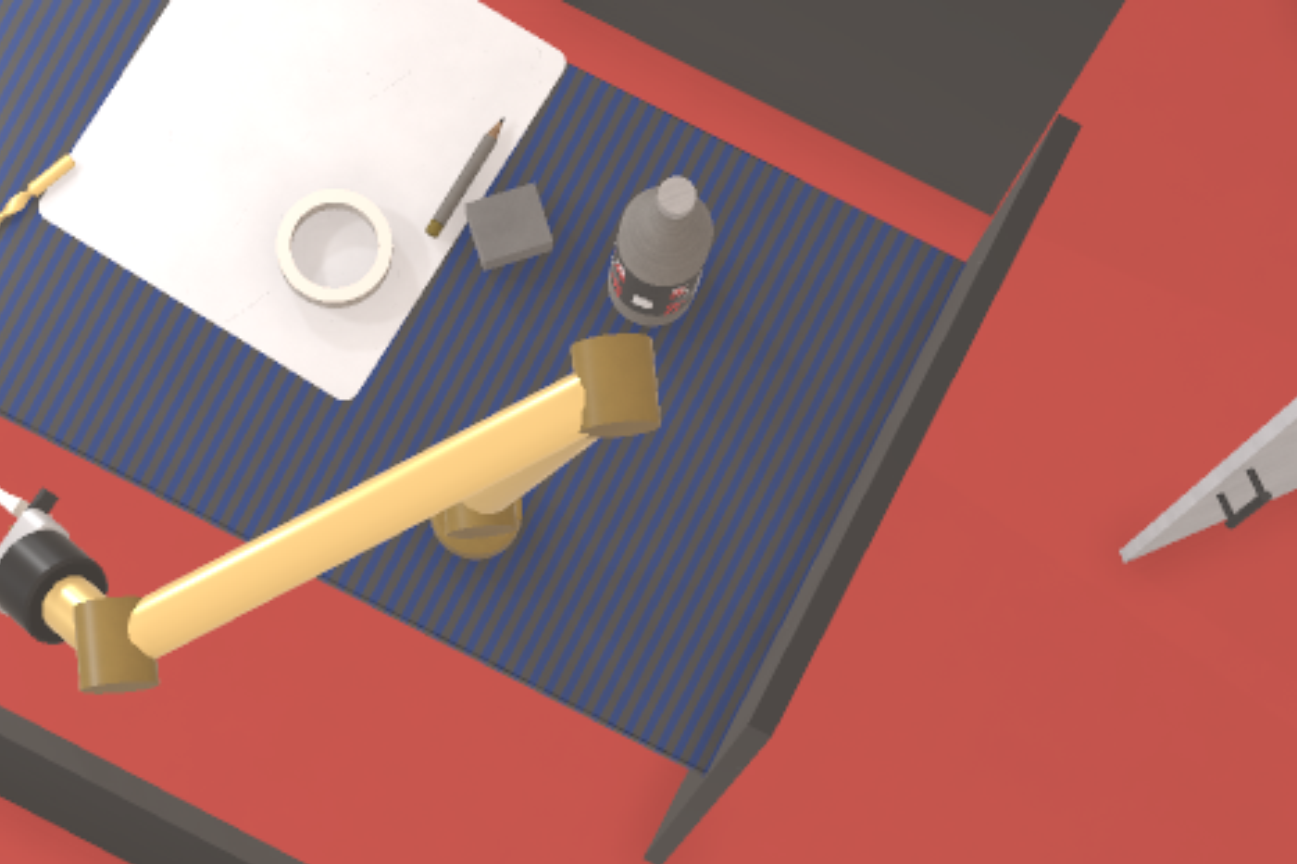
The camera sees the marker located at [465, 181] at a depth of 3.32 metres.
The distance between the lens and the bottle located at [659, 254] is 3.11 metres.
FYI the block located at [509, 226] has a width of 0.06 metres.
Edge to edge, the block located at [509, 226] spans 0.06 metres.
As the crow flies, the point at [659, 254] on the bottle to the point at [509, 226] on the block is 0.21 metres.
